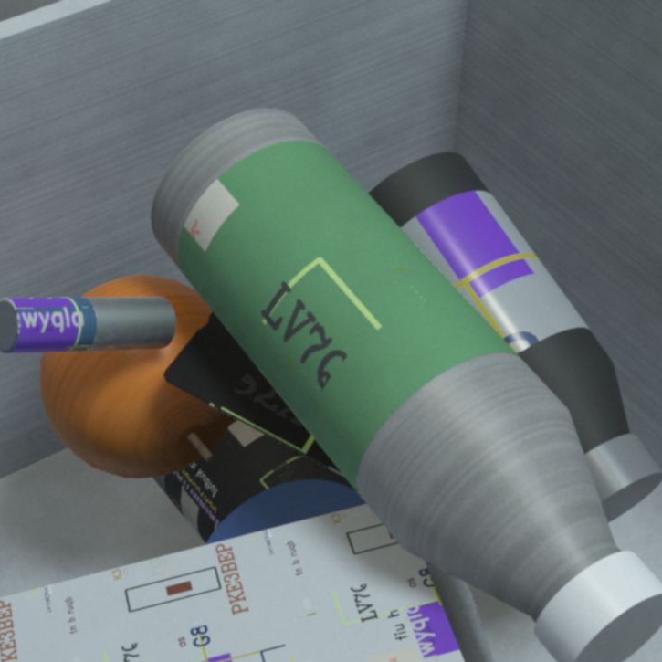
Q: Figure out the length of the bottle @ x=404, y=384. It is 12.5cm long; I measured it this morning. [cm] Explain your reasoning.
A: Real size ≈ 12.5 cm (from the question)
There's nothing to calculate: the length is 12.5 cm.
